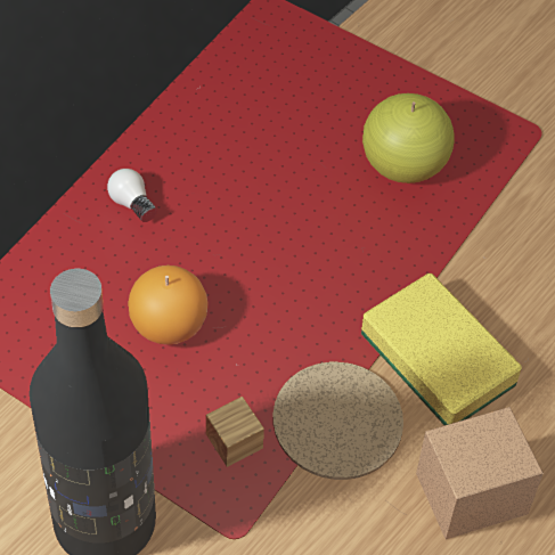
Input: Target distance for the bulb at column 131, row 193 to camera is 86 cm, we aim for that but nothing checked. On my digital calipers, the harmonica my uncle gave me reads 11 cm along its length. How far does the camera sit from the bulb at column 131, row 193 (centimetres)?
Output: 126.7 cm.
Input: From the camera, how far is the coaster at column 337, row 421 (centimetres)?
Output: 117.8 cm.
